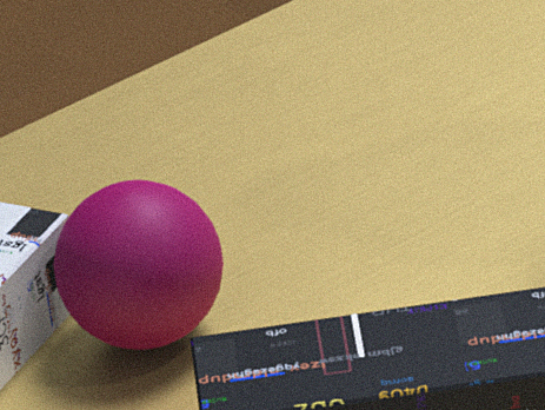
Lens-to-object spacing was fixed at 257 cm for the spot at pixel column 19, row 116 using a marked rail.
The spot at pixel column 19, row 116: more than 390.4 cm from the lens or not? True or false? False
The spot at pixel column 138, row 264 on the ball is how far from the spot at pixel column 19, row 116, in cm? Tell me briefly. 138.8 cm
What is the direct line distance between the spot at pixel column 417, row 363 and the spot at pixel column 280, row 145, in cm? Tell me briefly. Straight line: 18 cm.
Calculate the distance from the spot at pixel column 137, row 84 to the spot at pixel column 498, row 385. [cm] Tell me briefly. Straight line: 24.1 cm.
